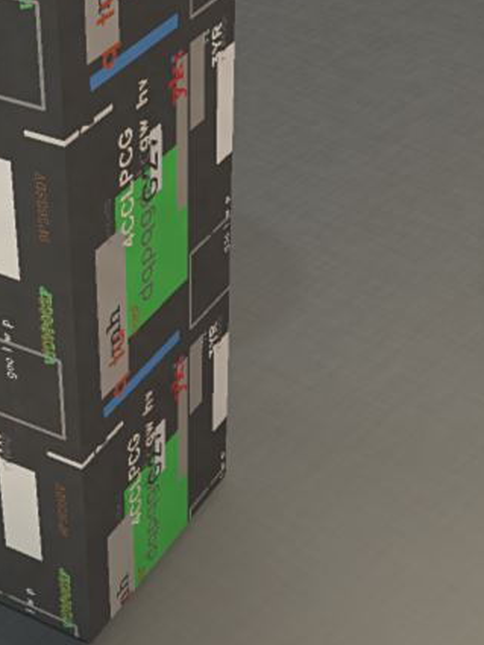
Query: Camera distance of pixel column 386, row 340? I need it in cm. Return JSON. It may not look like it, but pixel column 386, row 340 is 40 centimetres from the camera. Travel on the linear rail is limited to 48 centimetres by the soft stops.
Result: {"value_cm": 40}
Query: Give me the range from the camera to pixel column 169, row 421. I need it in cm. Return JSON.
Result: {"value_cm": 31.2}
